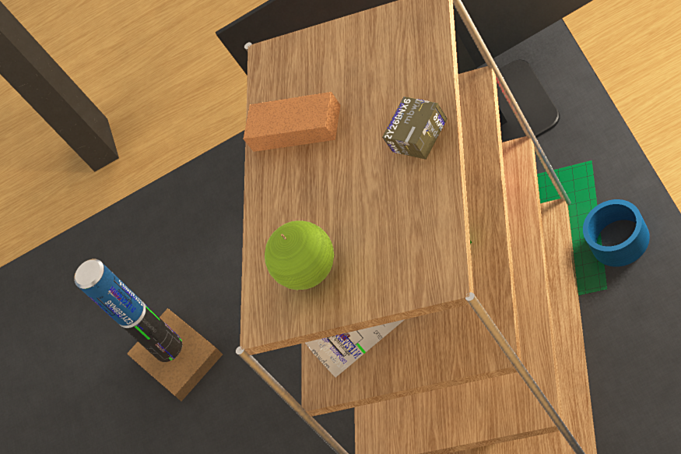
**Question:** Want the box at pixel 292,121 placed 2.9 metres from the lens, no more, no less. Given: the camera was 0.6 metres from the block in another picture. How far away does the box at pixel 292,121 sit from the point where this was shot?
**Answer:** about 2 metres

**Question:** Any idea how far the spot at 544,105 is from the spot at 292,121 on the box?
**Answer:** about 0.72 metres

